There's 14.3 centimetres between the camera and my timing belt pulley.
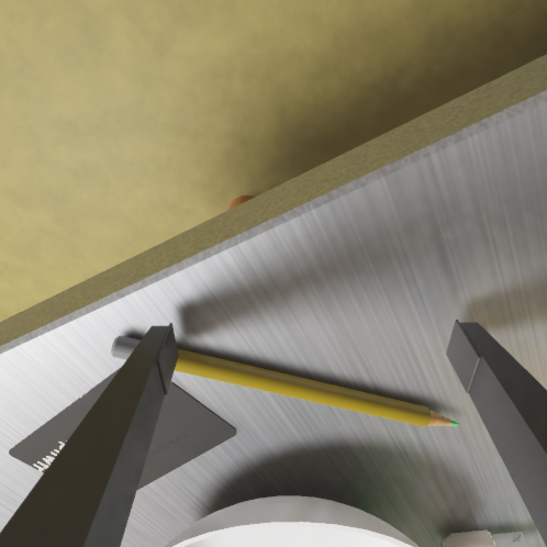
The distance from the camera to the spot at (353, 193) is 10.8 centimetres.
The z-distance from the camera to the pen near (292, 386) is 13.8 centimetres.
